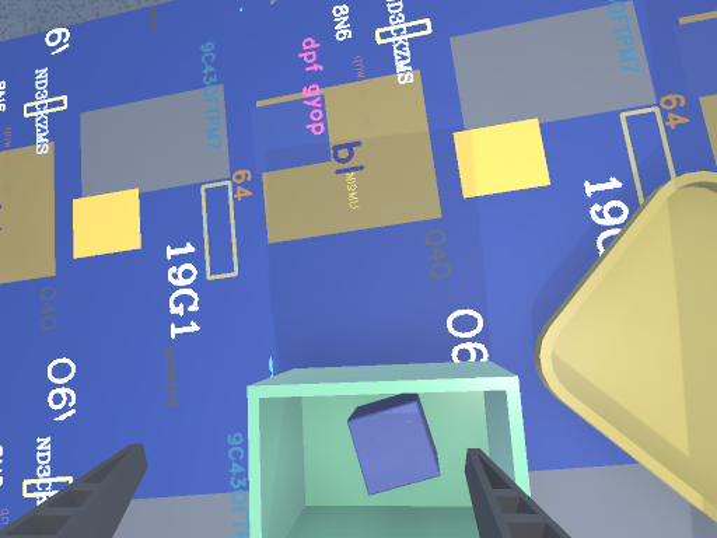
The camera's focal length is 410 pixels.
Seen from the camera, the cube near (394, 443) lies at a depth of 22.5 cm.
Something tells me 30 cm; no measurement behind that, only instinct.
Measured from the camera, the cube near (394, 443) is 22.5 cm away.
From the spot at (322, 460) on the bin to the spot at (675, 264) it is 25.5 cm.
